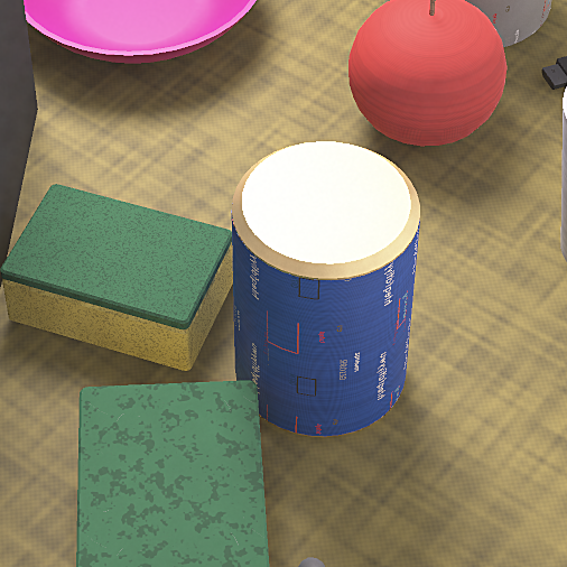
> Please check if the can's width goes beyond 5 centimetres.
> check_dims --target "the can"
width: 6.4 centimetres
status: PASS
Yes.
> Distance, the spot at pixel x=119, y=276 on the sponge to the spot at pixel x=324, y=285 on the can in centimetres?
11.3 centimetres.
